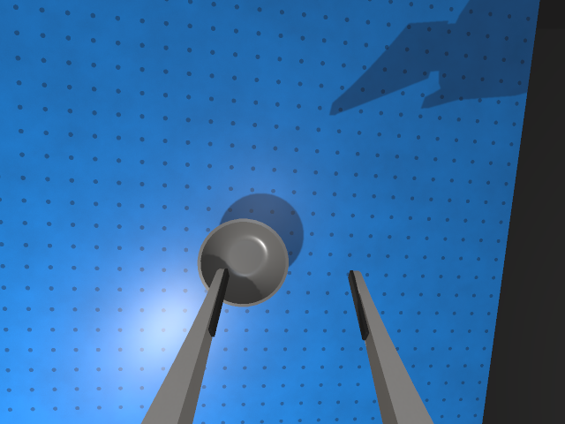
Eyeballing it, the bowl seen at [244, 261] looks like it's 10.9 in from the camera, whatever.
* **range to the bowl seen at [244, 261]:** 9.8 in
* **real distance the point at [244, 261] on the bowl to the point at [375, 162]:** 7 in
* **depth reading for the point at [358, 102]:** 9.7 in
